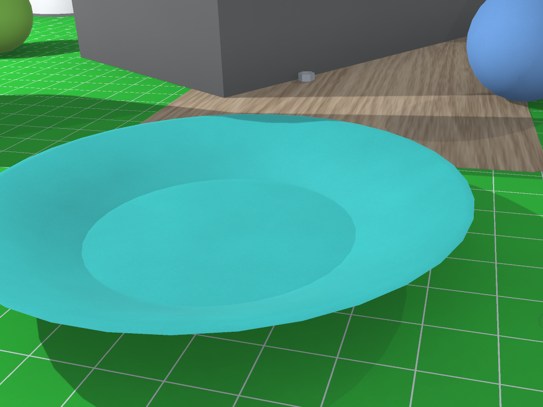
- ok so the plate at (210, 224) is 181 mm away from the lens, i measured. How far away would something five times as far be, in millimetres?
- Going by the figure you gave, it's 905 mm.
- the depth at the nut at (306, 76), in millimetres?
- Depth: 341 mm.
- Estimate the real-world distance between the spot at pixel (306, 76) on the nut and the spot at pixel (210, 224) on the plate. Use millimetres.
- I get 181 mm.
